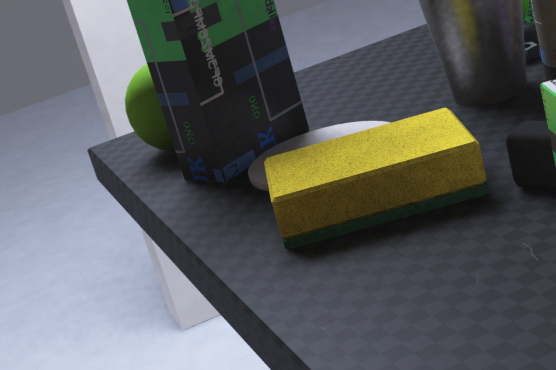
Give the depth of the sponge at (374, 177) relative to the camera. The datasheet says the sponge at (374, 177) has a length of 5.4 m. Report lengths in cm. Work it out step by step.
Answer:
5.4 m can't be right, so I'll go by the picture.
True size: about 11.0 cm
Edges: (272, 205), (479, 147)
Size in the image = sqrt((479 - 272)^2 + (205 - 147)^2) = 215 px
Focal length: about 1040 px
Distance = focal length * true size / size in the image = 1040 * 11.0 / 215 = 53.2 cm
